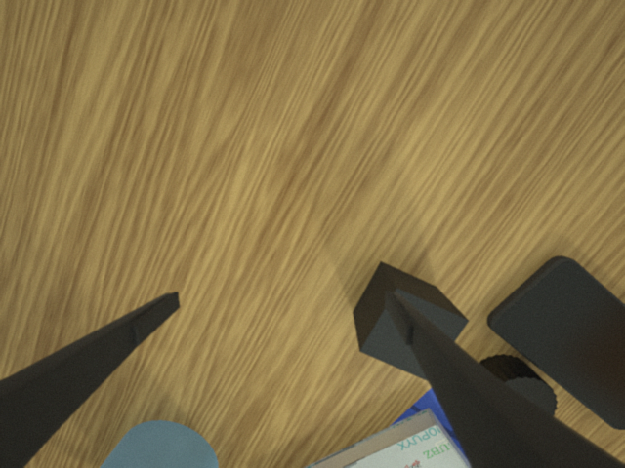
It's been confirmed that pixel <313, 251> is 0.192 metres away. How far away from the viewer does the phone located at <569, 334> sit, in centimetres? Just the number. 18.7
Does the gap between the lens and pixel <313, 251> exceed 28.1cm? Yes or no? no
